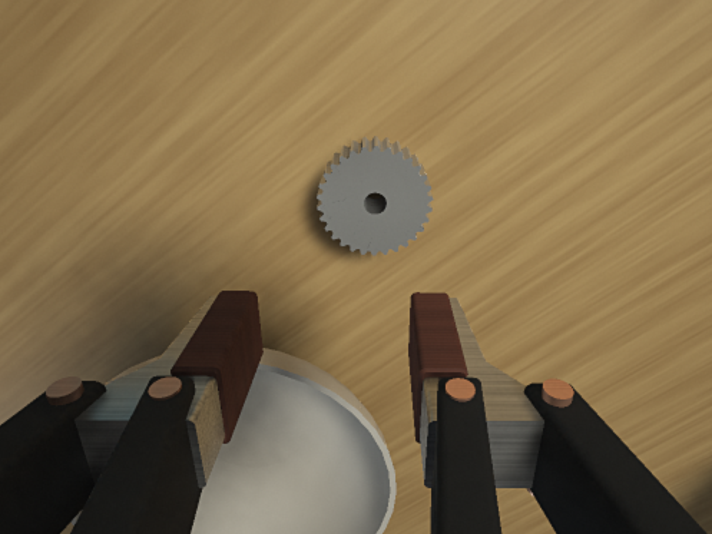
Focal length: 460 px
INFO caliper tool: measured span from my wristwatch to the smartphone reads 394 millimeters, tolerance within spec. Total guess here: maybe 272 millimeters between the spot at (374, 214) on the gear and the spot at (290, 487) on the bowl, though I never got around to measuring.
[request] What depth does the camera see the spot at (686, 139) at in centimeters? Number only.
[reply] 19.9
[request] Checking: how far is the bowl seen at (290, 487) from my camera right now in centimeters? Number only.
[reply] 29.7
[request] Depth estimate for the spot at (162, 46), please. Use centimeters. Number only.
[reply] 19
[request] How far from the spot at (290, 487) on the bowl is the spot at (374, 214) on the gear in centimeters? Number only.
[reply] 18.9
